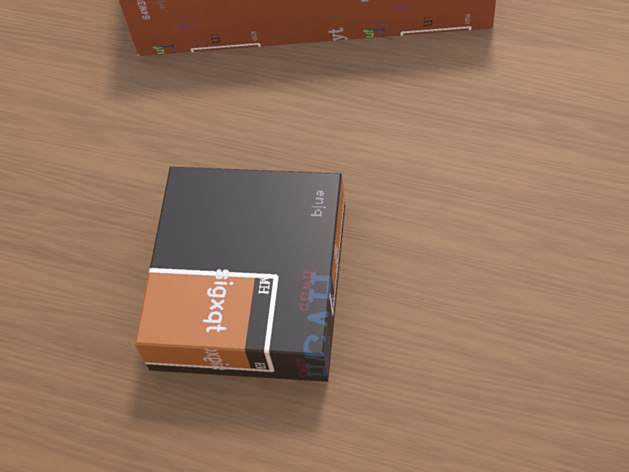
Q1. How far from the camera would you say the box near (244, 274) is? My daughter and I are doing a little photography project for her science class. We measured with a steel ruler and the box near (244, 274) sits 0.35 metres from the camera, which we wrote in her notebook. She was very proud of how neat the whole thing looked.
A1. 0.35 metres

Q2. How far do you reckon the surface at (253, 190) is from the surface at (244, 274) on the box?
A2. 0.03 metres

